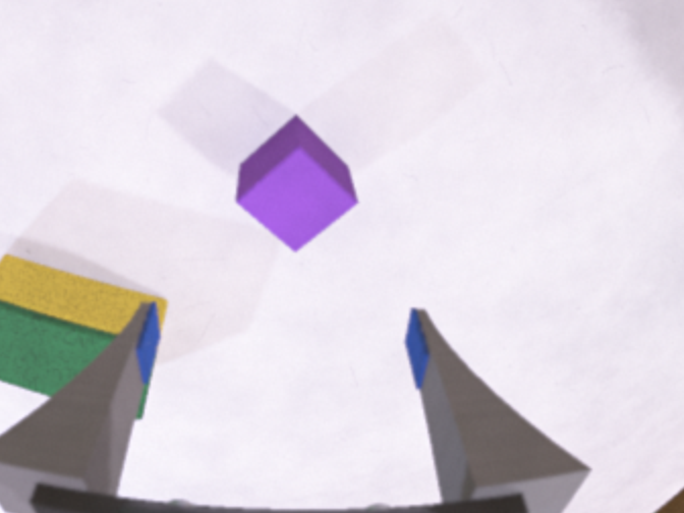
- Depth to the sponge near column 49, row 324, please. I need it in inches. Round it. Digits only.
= 9
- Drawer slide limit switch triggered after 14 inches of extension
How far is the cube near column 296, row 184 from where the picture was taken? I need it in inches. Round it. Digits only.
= 8
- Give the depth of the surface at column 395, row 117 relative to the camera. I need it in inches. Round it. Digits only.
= 9
